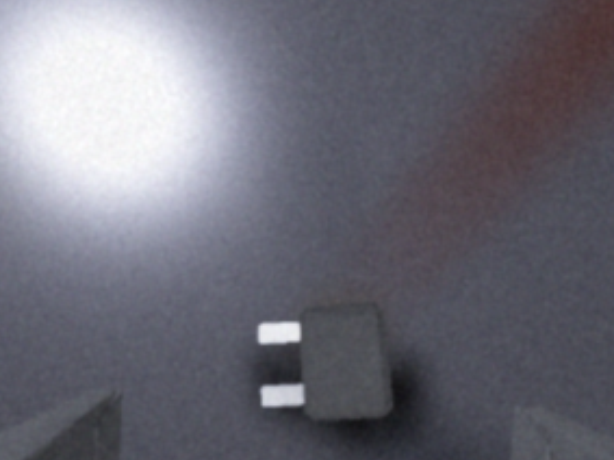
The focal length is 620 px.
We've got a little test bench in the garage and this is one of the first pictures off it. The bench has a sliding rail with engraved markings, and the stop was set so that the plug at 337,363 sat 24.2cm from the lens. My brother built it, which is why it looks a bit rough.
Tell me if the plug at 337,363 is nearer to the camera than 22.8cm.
no

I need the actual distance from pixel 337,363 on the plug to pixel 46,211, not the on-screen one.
14.8cm

